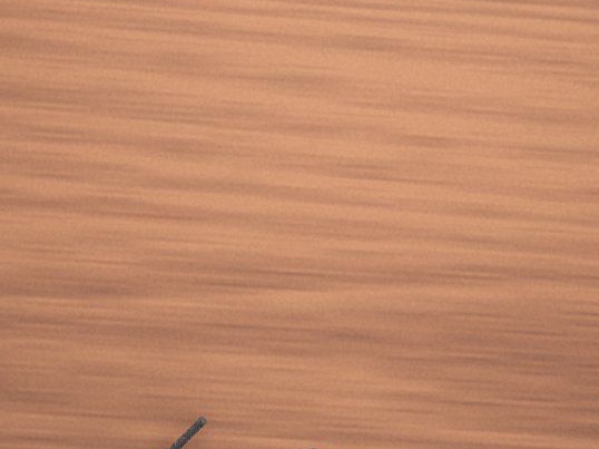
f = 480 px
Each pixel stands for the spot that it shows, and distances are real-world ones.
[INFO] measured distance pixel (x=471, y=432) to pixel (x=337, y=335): 0.077 m.
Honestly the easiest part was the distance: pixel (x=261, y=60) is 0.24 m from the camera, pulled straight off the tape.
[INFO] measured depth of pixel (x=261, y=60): 0.24 m.
